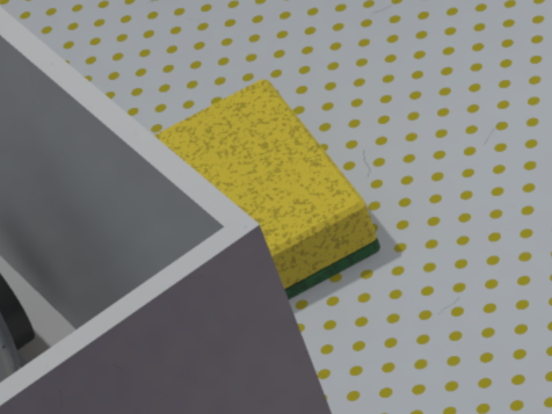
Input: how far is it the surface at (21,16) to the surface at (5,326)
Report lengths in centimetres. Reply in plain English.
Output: I get 36.5 centimetres.
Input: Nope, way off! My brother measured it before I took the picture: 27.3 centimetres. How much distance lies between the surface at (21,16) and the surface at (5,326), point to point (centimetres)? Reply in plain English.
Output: Straight line: 27.3 centimetres.
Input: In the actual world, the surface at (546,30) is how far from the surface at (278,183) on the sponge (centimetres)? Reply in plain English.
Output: 11.8 centimetres
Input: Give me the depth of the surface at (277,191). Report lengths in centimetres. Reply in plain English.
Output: It's 88.4 centimetres away.
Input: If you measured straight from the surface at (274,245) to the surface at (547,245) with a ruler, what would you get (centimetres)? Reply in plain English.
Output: It comes to 8.6 centimetres.
